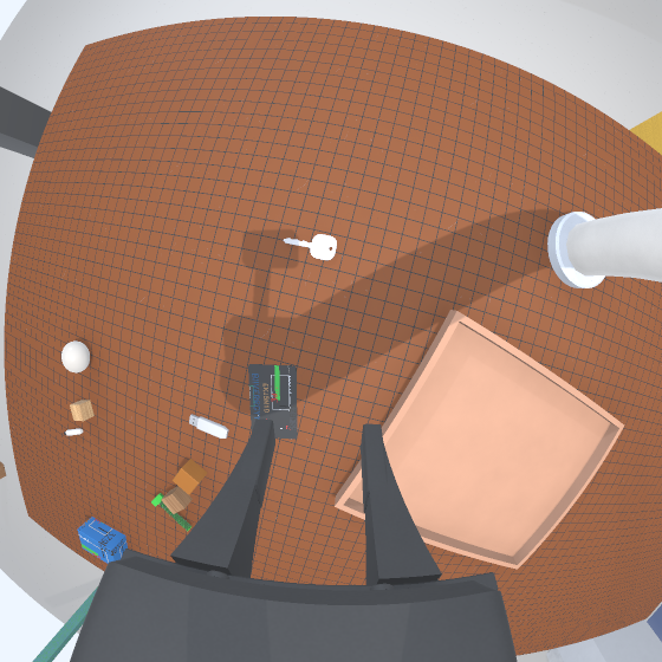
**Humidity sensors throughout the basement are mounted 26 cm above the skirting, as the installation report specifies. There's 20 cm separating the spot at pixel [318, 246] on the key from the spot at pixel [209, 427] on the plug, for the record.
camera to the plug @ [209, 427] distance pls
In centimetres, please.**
~29.8 cm

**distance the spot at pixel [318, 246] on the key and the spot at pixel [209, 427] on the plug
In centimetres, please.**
20 cm

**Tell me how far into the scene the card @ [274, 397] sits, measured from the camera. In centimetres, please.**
~29.5 cm

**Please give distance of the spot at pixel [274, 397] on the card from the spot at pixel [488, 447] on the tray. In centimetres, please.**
~21.3 cm

